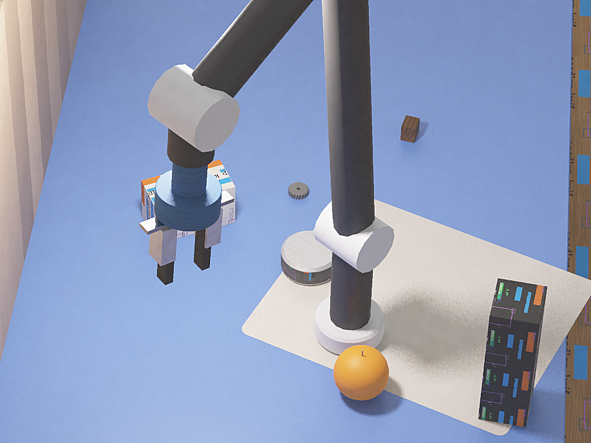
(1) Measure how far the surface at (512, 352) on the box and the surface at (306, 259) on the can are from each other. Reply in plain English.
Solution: Around 0.41 m, point to point.
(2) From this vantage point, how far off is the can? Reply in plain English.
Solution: Roughly 3.57 m.
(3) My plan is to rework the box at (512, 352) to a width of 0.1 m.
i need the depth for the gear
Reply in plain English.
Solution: Looks like 3.71 m.
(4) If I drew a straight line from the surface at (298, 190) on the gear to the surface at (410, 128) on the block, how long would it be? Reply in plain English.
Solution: 0.21 m or so.
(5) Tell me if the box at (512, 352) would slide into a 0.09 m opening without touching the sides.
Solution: yep
